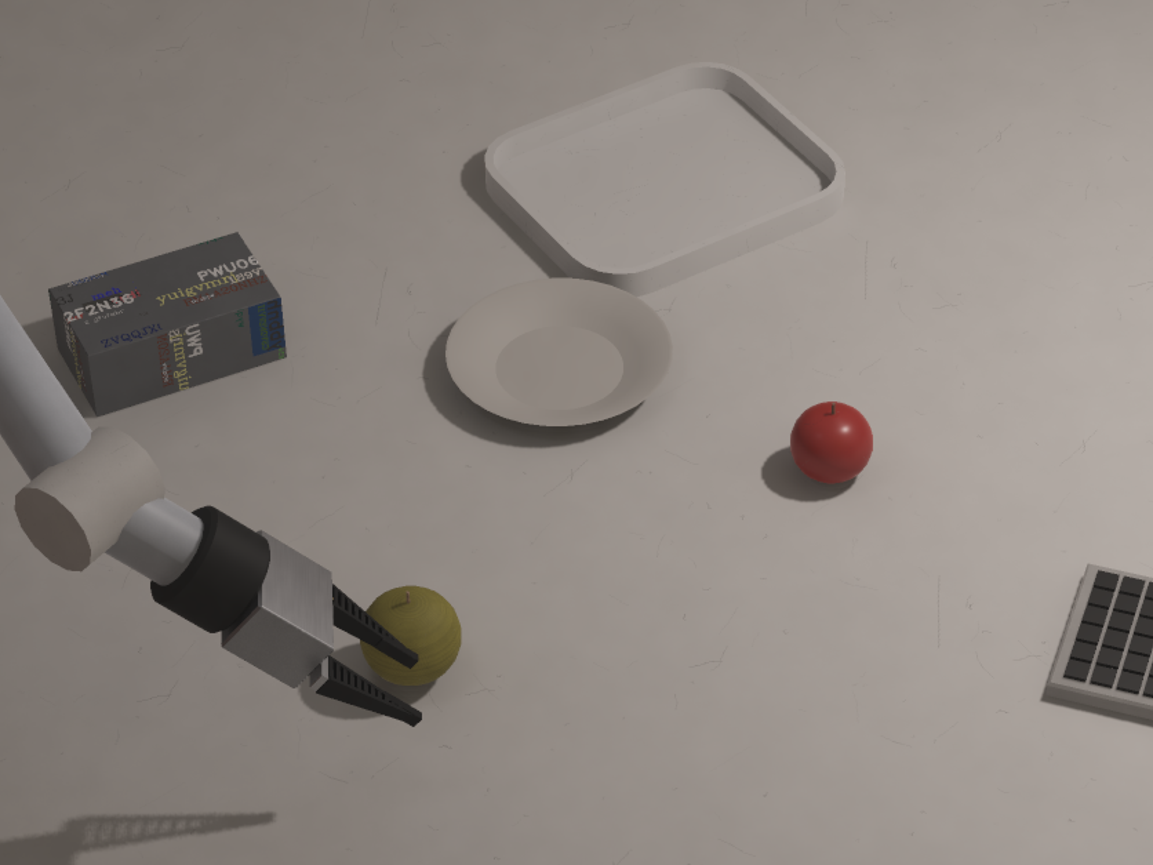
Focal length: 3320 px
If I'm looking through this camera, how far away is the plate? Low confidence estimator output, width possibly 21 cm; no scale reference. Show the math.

Actual size ~ 17.6 cm
Edges: (446, 352), (672, 352)
Apparent size = 672 - 446 = 226 px
Depth = focal length * actual size / apparent size = 3320 * 17.6 / 226 = 258.5 cm
